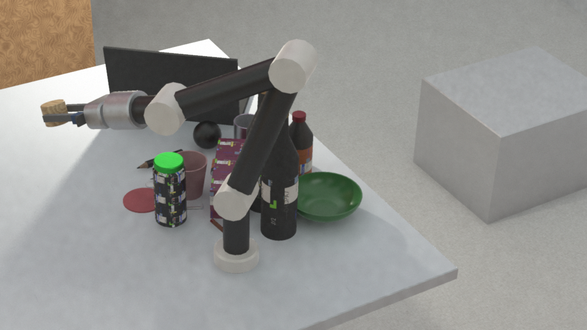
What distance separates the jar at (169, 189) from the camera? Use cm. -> 224cm
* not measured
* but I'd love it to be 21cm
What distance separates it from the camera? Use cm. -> 224cm
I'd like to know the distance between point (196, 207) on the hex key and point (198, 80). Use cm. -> 35cm
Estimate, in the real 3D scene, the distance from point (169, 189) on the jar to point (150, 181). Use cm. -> 21cm
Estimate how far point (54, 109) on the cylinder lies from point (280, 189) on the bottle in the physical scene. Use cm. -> 47cm
